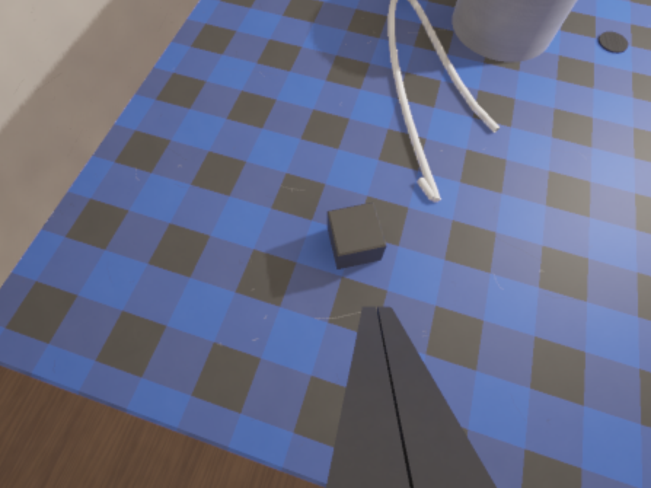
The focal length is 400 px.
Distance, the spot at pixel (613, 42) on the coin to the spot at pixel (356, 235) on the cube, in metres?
The direct distance between the spot at pixel (613, 42) on the coin and the spot at pixel (356, 235) on the cube works out to 0.277 m.

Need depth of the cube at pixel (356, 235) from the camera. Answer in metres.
Seen from the camera, the cube at pixel (356, 235) lies at a depth of 0.215 m.

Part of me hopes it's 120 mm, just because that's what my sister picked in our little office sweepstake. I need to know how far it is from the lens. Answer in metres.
The cube at pixel (356, 235) is at a depth of 0.215 m.

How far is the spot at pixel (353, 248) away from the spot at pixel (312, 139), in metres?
The direct distance between the spot at pixel (353, 248) and the spot at pixel (312, 139) works out to 0.097 m.

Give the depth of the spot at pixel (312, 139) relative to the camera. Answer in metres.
The distance from the camera to the spot at pixel (312, 139) is 0.268 m.

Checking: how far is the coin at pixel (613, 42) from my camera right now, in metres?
The coin at pixel (613, 42) has a depth from the camera of 0.295 m.

